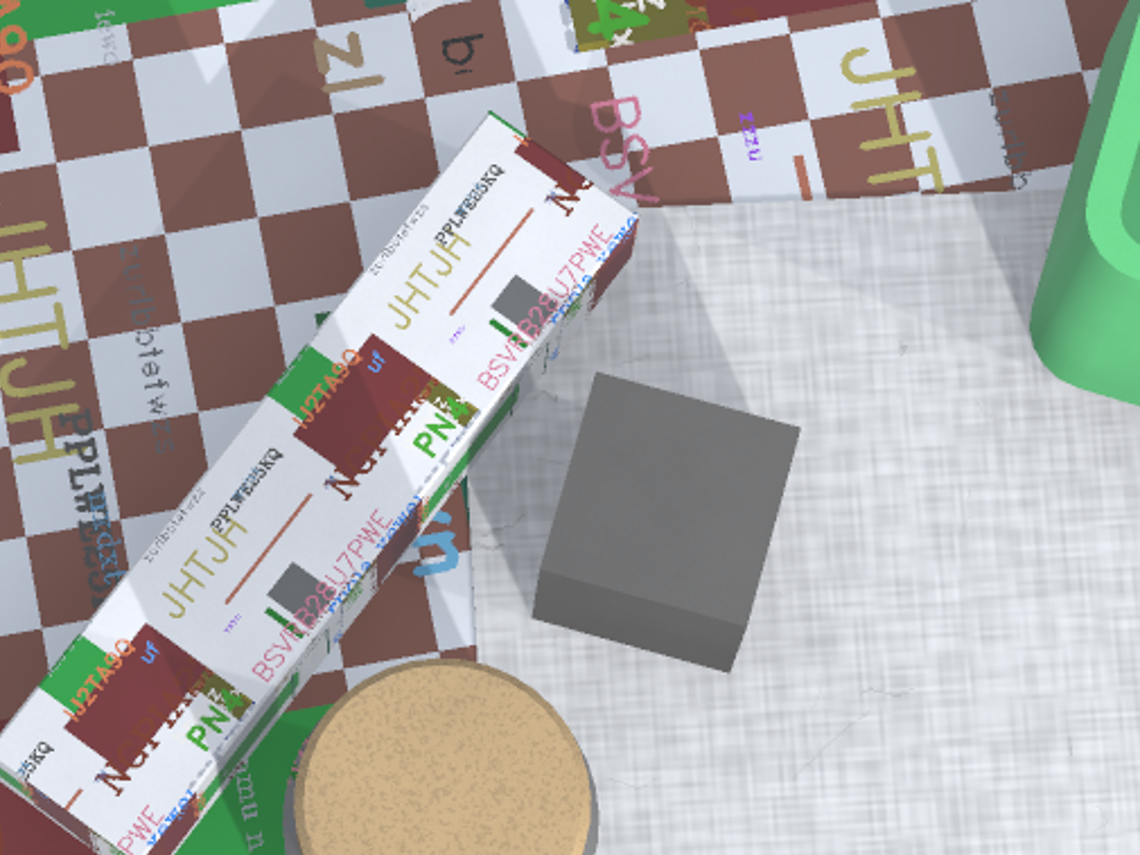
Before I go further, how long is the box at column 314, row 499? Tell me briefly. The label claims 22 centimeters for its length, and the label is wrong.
It's 19.5 centimeters long.

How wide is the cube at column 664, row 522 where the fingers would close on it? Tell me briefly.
roughly 4.9 centimeters

